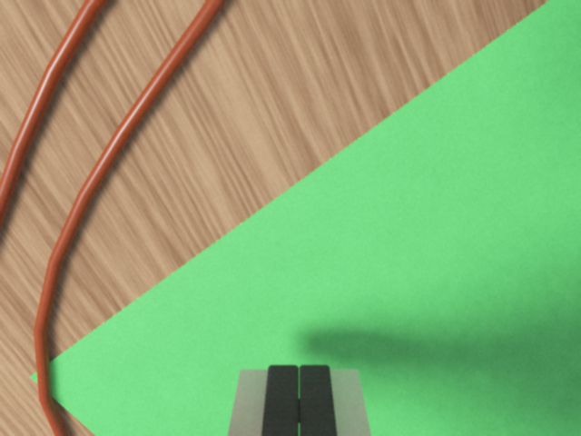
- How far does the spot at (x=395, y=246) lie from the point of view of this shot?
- 11 cm.
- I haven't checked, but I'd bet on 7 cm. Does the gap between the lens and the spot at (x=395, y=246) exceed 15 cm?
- No.
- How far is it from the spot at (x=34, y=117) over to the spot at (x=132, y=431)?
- 10 cm.
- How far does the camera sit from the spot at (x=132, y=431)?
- 13 cm.
